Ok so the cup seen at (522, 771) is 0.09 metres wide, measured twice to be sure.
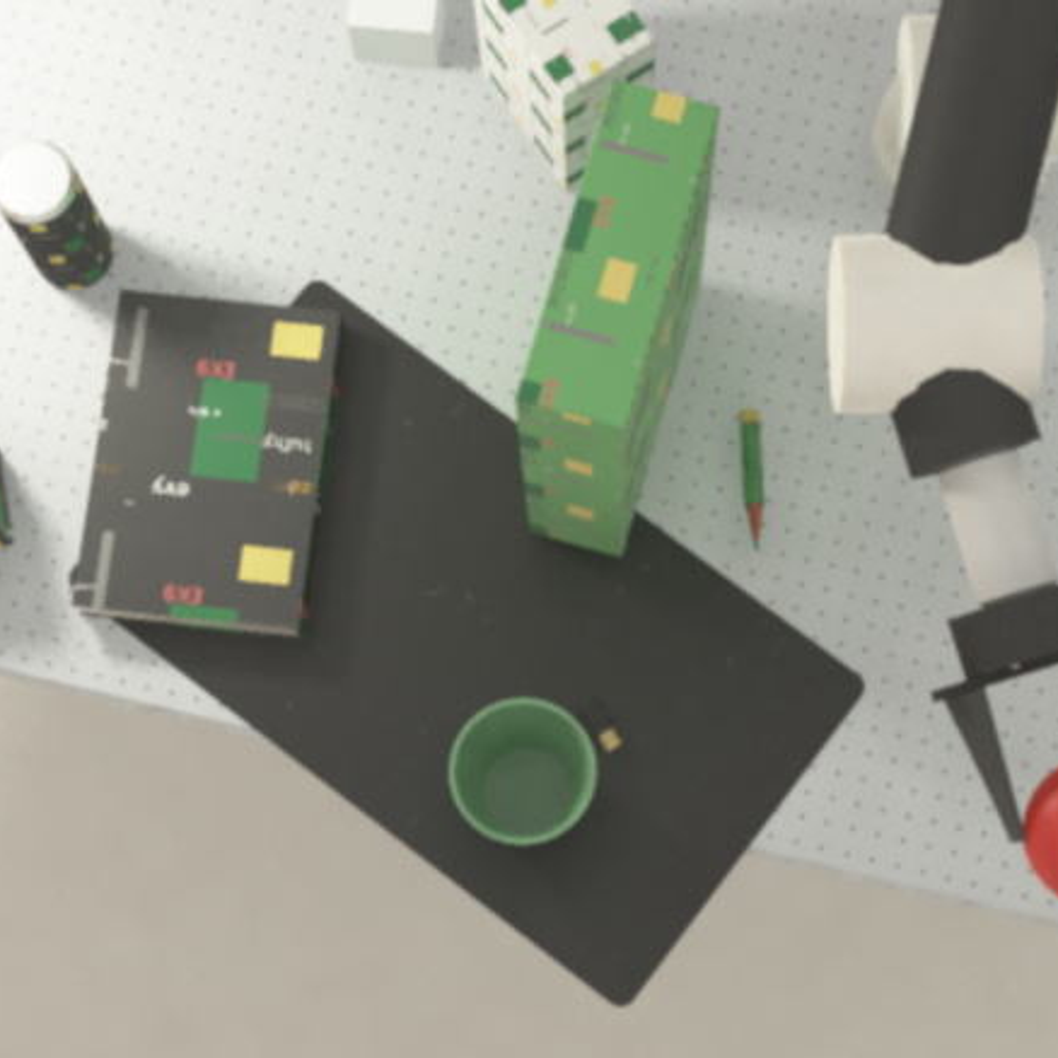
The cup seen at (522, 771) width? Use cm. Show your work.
Actual size ≈ 9.0 cm (as stated)
There's nothing to calculate: the width is 9.0 cm.
